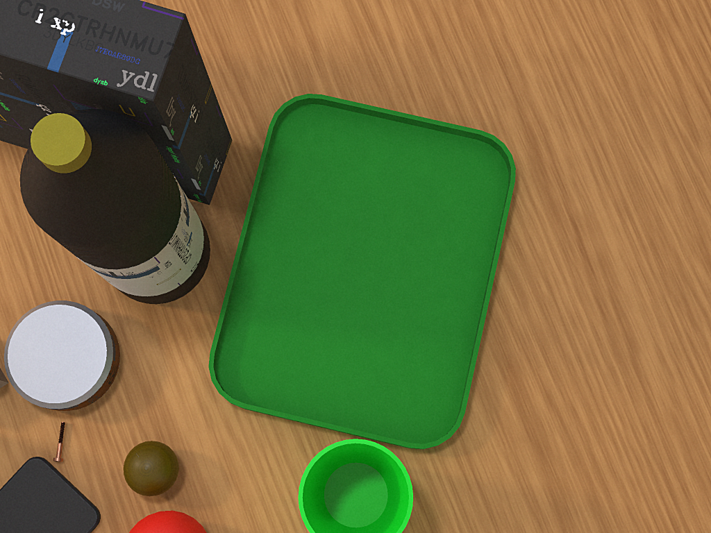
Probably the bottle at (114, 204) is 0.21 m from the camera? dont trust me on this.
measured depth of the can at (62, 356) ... 0.88 m
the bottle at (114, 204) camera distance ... 0.67 m
